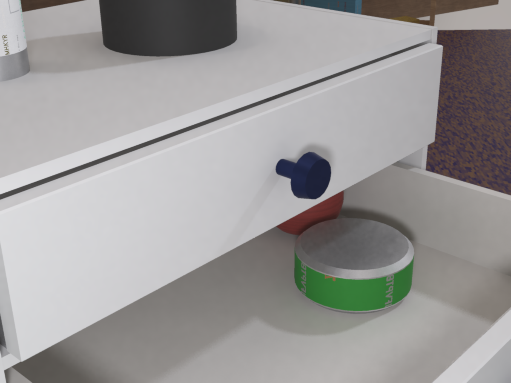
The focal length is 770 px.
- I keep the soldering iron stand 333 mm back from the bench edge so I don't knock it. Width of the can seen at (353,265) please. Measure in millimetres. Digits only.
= 82
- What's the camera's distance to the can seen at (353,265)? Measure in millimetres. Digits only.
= 519
